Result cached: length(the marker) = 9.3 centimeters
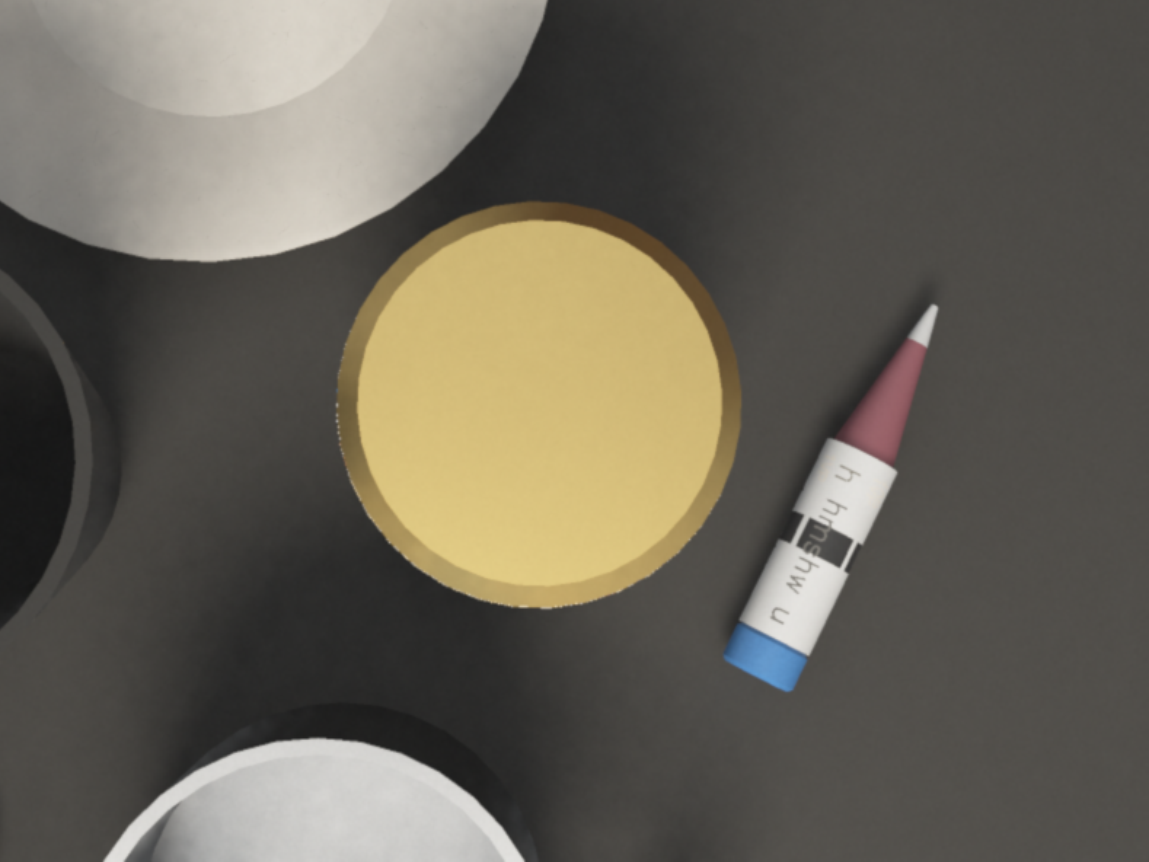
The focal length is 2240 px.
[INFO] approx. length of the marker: 9.3 centimeters
